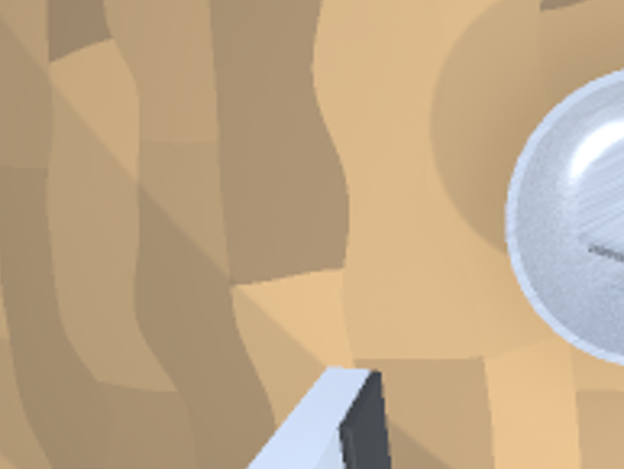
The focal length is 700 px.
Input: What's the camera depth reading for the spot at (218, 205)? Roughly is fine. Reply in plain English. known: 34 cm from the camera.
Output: In camera coordinates, the spot at (218, 205) has a depth of 34 cm.
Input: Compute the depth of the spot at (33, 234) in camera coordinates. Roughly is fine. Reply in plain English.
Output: The z-distance from the camera to the spot at (33, 234) is 38 cm.
